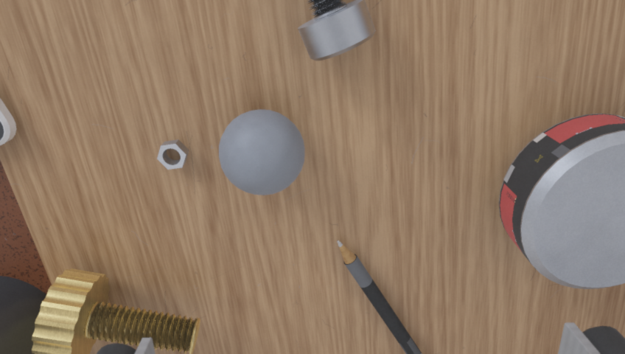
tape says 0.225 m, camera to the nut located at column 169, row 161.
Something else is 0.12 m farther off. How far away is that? 0.345 m.
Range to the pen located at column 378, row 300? Approximately 0.256 m.
